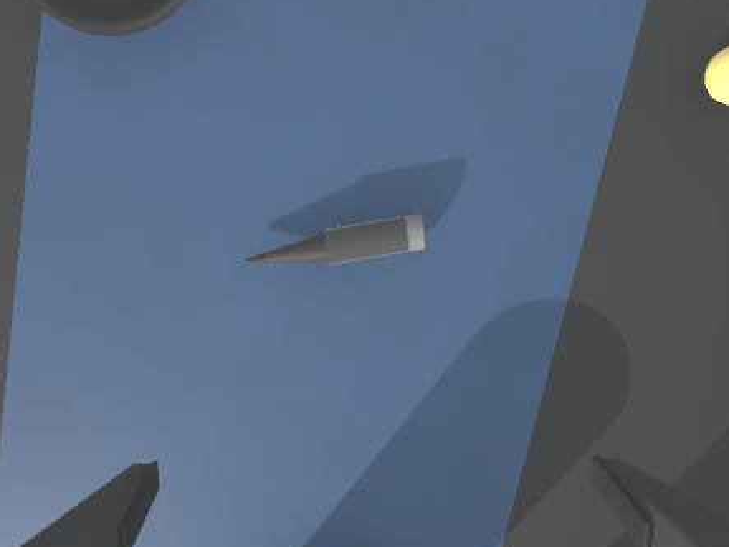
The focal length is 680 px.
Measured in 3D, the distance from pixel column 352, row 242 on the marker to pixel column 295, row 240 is 1.3 inches.
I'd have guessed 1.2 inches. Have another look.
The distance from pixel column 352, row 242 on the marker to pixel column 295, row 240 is 1.3 inches.
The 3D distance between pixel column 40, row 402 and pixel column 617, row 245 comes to 11.8 inches.
